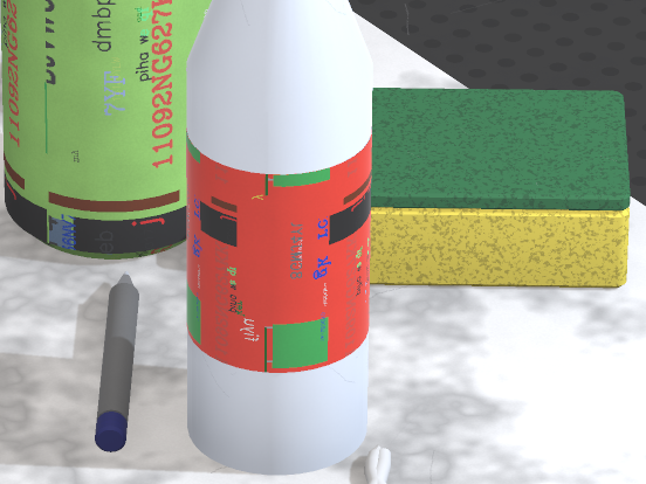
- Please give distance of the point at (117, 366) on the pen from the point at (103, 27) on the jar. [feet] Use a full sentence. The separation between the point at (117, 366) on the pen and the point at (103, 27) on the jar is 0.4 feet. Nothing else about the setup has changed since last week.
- As the crow flies, the point at (117, 366) on the pen to the point at (103, 27) on the jar is 0.4 feet.
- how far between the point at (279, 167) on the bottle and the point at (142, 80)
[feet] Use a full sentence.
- As the crow flies, the point at (279, 167) on the bottle to the point at (142, 80) is 0.5 feet.
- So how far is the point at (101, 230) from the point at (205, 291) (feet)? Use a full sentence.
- The Euclidean distance from the point at (101, 230) to the point at (205, 291) measures 0.5 feet.
